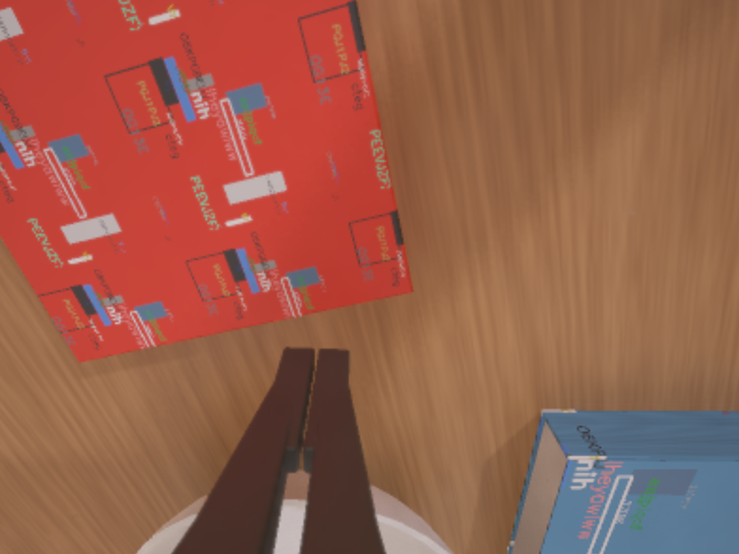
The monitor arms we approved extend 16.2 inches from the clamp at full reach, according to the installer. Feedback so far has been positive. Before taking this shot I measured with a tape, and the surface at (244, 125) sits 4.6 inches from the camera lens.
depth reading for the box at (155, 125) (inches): 4.6
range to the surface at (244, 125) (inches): 4.6
